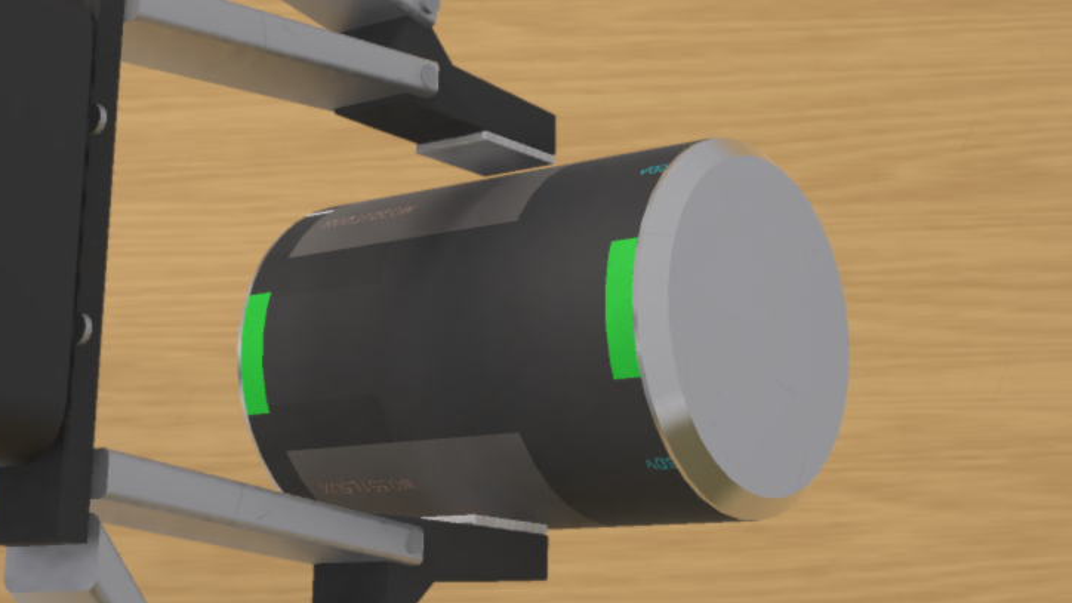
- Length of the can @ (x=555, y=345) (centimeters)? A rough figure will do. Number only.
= 13
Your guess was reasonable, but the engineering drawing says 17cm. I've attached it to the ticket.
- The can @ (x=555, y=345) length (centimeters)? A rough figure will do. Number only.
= 17
